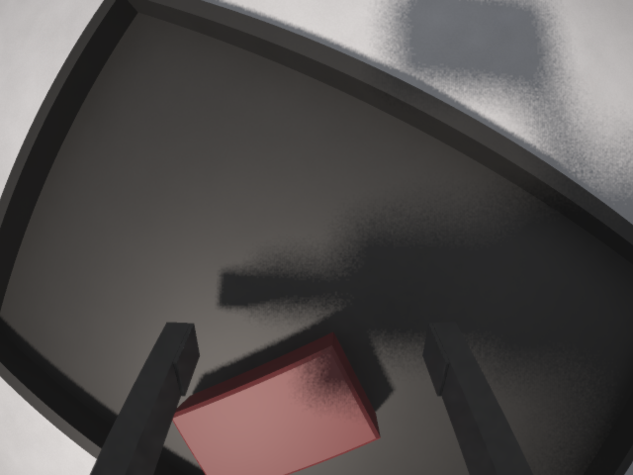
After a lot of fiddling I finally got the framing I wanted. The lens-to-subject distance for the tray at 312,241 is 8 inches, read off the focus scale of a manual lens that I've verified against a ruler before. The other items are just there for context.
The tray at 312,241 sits 8 inches from the camera.
